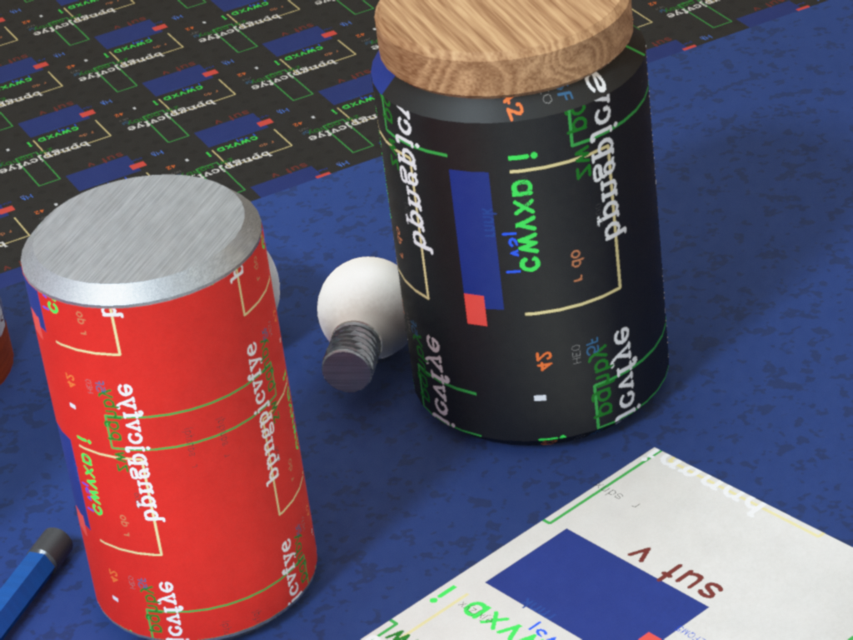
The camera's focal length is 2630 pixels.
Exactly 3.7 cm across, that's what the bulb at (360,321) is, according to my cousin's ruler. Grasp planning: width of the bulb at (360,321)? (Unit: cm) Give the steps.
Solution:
Physical size ≈ 3.7 cm (from the question)
There's nothing to calculate: the width is 3.7 cm.
